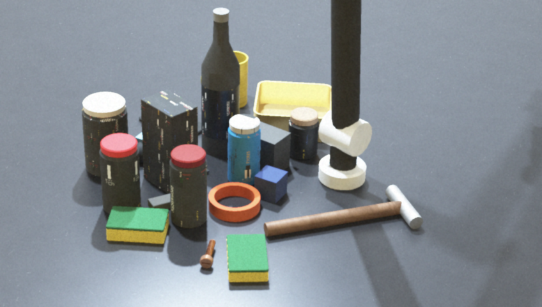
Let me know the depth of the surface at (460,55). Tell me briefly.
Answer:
Roughly 2.55 m.
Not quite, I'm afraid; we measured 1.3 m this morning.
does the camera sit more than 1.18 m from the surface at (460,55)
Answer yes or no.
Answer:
yes
